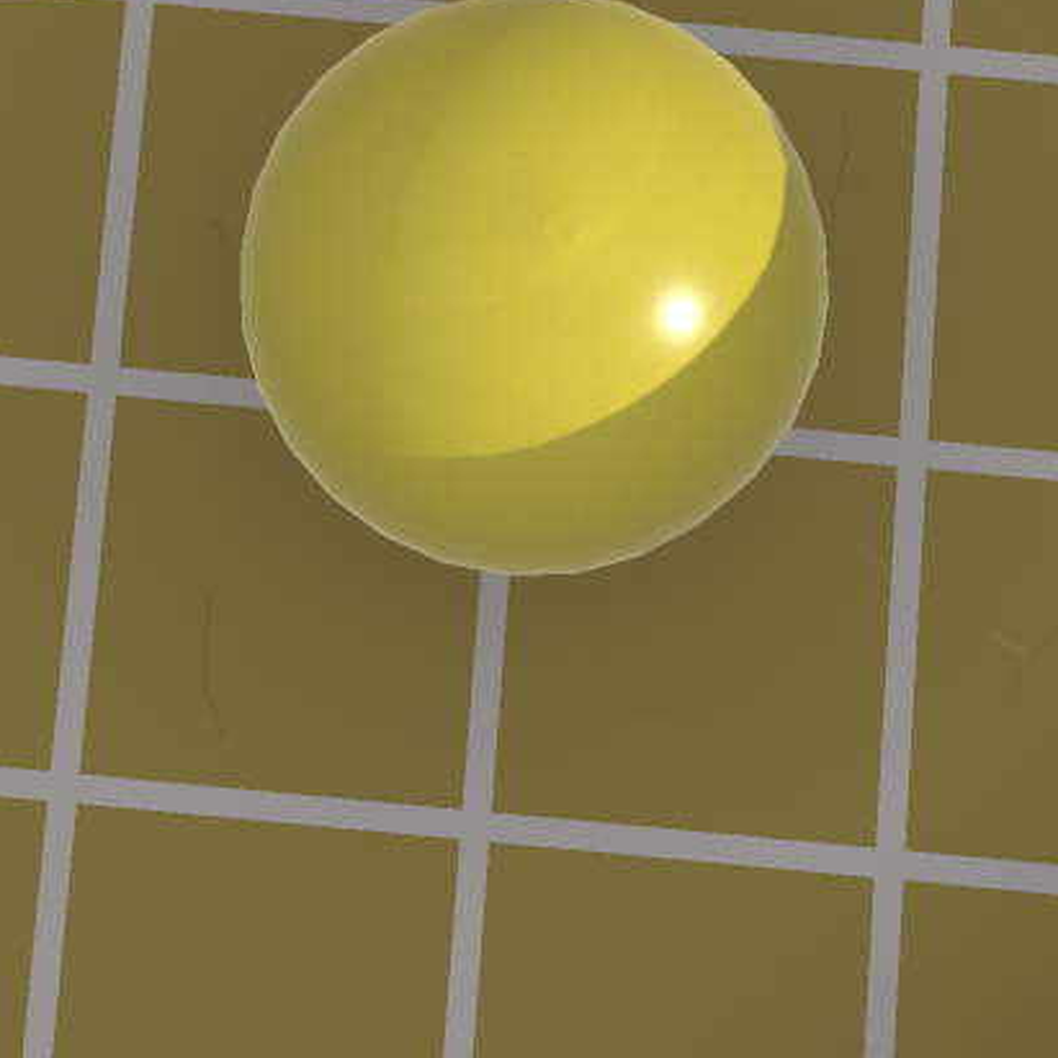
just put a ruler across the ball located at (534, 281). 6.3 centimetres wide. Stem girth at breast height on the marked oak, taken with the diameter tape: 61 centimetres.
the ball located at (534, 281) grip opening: 6.3 centimetres
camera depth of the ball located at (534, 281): 34.2 centimetres
